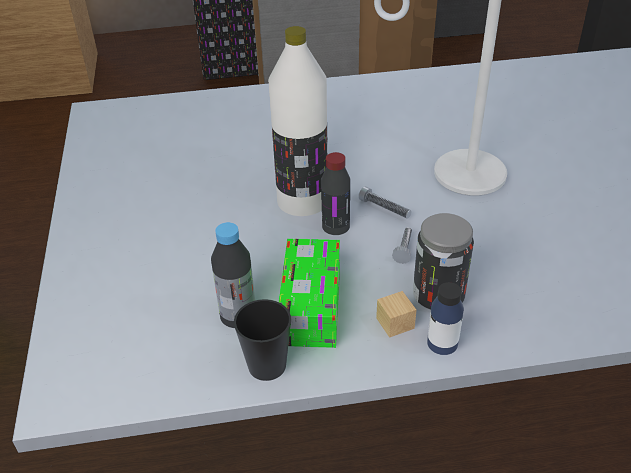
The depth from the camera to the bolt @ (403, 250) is 111.6 cm.
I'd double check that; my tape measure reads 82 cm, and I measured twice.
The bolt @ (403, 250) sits 82 cm from the camera.
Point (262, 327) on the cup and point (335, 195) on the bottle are 19.2 cm apart.
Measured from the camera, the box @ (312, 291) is 73.9 cm away.
